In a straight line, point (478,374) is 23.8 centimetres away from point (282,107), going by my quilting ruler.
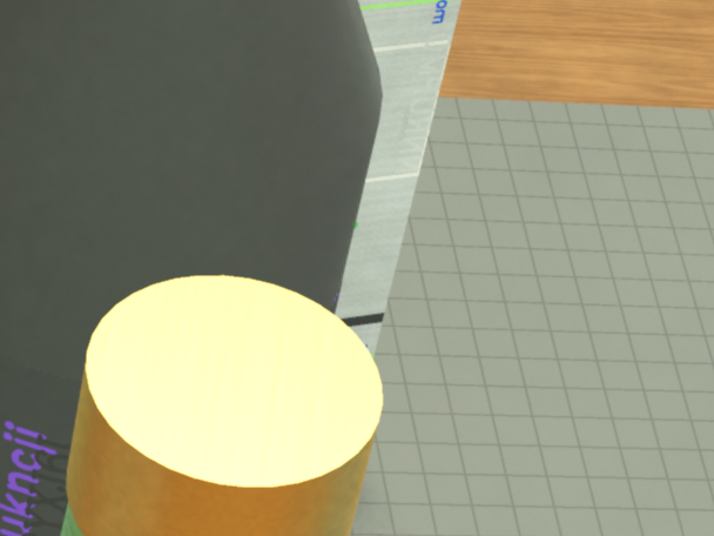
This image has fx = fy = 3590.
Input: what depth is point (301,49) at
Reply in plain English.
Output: The distance from the camera to point (301,49) is 48.8 centimetres.
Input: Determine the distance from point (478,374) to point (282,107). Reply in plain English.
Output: The distance from point (478,374) to point (282,107) is 23.8 centimetres.
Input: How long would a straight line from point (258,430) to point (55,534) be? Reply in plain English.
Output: A straight line from point (258,430) to point (55,534) would be 21.8 centimetres long.
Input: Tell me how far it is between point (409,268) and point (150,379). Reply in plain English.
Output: Straight-line distance, point (409,268) to point (150,379): 42.4 centimetres.
